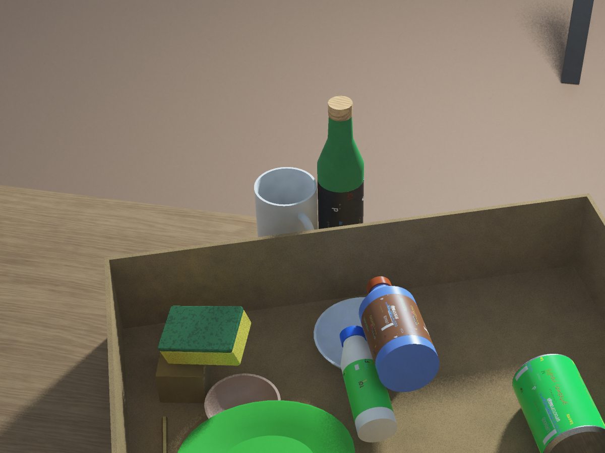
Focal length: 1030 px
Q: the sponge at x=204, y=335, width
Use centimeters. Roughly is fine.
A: 7 cm
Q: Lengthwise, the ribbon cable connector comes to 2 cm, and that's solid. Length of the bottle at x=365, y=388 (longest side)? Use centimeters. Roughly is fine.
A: 14 cm
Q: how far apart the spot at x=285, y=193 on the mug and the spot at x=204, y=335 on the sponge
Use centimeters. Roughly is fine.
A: 30 cm
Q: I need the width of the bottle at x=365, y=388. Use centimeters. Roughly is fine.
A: 4 cm
